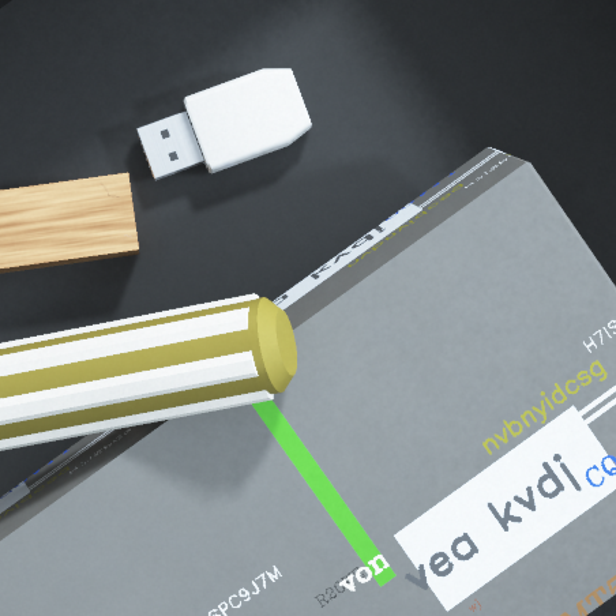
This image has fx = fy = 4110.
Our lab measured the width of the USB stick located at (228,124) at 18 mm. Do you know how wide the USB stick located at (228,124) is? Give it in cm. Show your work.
Actual size = 1.8 cm, as given
So the width is 1.8 cm.
